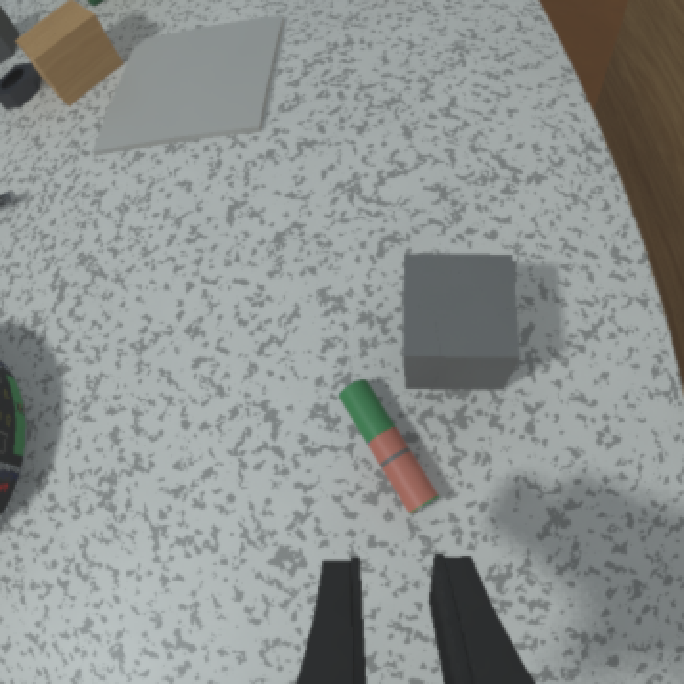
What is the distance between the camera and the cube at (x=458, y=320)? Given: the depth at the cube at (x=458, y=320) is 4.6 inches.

4.6 inches

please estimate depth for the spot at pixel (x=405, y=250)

6 inches

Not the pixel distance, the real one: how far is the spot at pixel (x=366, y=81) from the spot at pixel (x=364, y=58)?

0.5 inches

